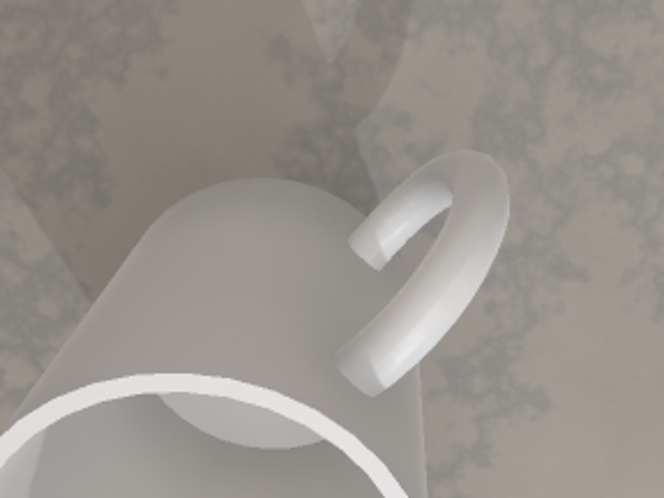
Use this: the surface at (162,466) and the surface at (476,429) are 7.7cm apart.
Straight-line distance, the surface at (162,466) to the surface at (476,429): 7.7cm.
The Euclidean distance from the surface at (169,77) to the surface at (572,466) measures 13.4cm.
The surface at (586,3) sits 21cm from the camera.
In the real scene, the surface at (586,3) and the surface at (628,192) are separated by 4.2cm, point to point.
